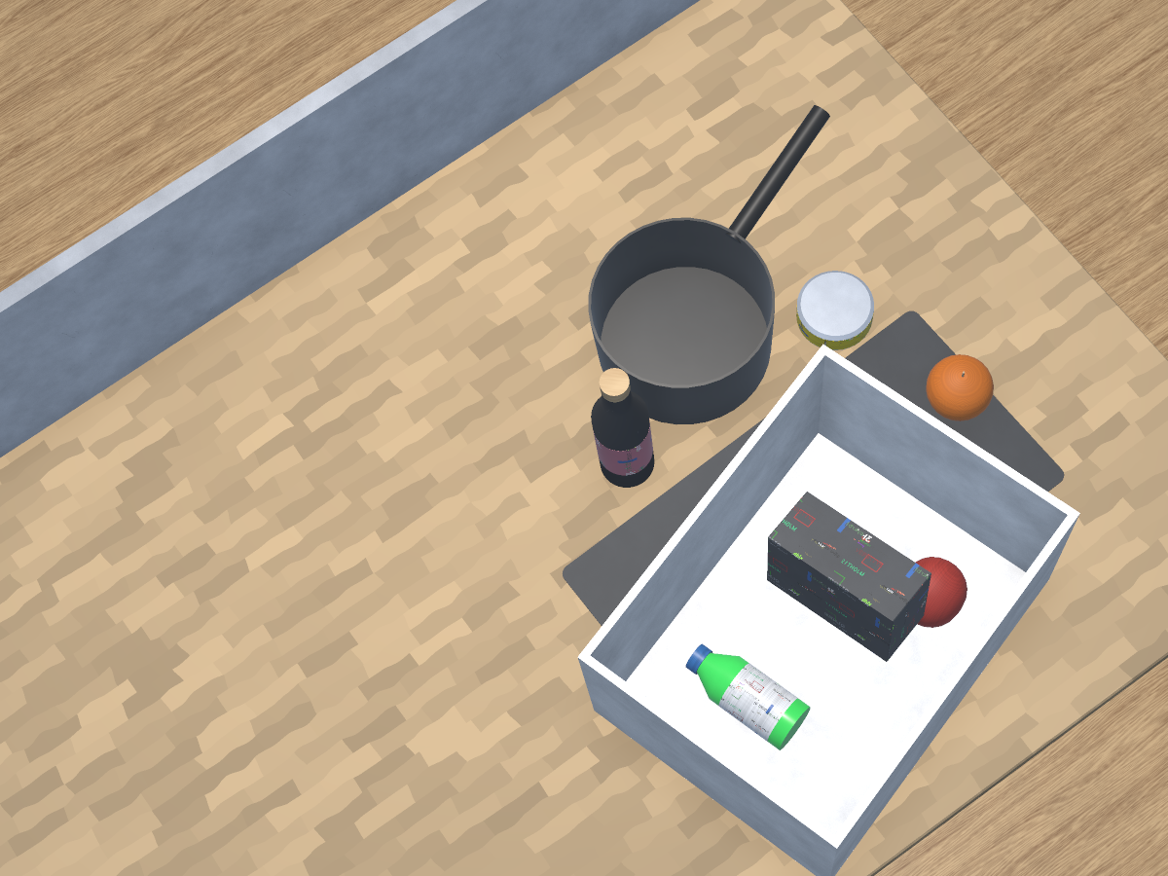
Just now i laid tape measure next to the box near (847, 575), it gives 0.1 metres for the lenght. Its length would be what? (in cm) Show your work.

Physical size = 10.0 cm (as stated)
No estimate is needed, so the answer is 10.0 cm.
